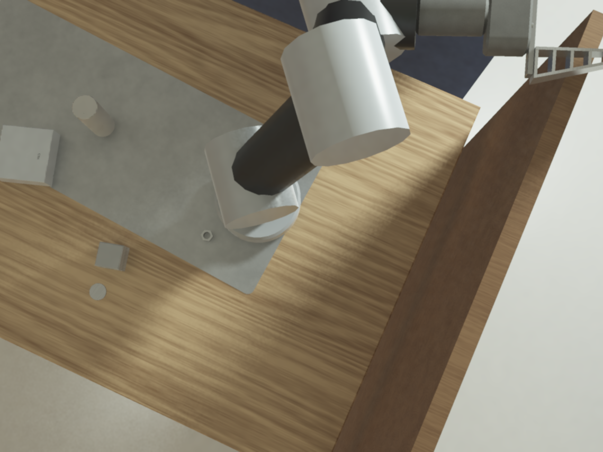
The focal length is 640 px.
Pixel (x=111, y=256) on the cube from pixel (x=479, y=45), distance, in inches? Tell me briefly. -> Close to 30.4 inches.
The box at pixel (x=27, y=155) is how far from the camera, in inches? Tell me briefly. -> Depth: 37.4 inches.
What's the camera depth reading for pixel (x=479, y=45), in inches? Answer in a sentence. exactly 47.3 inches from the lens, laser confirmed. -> The depth is 47.3 inches.
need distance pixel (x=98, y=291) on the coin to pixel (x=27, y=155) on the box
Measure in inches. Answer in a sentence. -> It comes to 9 inches.
